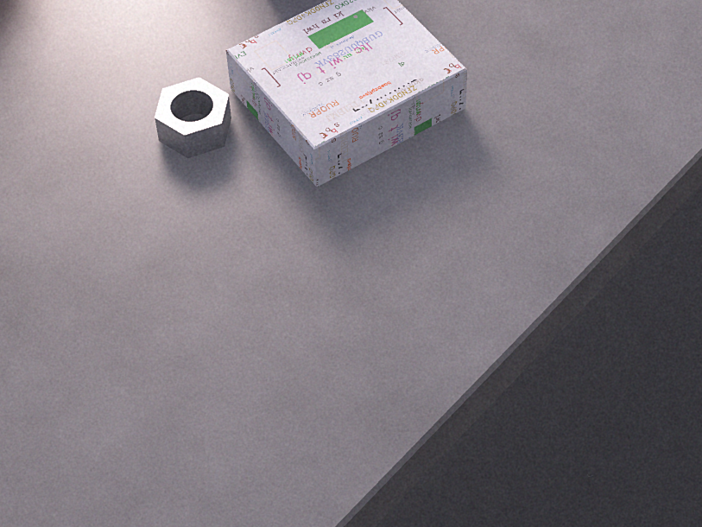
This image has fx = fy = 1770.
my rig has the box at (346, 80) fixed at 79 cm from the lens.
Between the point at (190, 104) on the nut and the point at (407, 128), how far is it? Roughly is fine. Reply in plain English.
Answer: 10 cm
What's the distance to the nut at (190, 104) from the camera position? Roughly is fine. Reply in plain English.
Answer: The camera is 81 cm from the nut at (190, 104).
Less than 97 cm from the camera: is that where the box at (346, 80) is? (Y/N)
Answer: Y
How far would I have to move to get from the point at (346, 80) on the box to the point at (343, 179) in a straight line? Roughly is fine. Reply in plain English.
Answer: Straight line: 4 cm.
